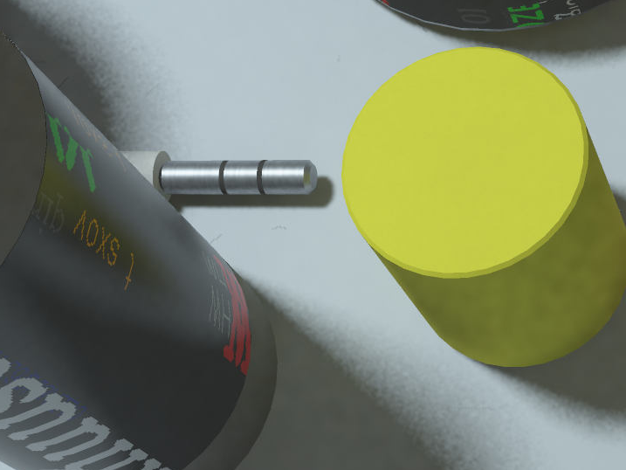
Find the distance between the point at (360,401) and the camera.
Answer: 0.317 m
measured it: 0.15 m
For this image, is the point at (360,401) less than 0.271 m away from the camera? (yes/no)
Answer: yes
